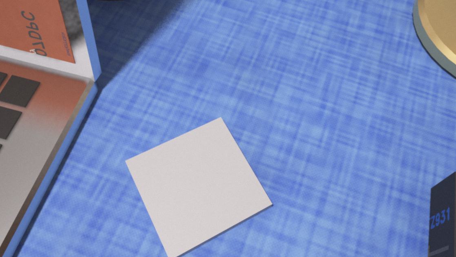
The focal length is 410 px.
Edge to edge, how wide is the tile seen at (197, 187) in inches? 2.2
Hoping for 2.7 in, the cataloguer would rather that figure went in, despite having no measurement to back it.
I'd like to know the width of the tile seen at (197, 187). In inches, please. 2.2
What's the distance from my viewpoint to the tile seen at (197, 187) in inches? 8
